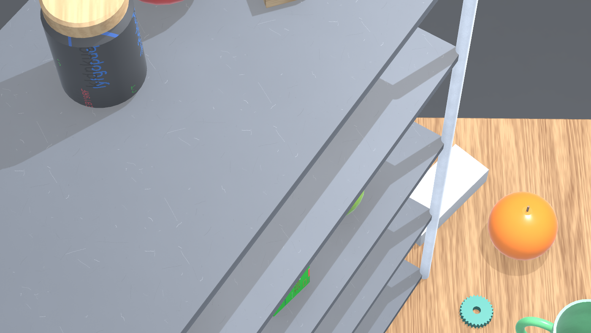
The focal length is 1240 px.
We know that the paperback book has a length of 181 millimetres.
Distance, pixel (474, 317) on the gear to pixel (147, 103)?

Measured point to point, pixel (474, 317) on the gear and pixel (147, 103) are 658 millimetres apart.

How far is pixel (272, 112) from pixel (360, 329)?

A straight line from pixel (272, 112) to pixel (360, 329) would be 591 millimetres long.

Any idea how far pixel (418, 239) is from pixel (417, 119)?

A string stretched from pixel (418, 239) to pixel (417, 119) would measure 175 millimetres.

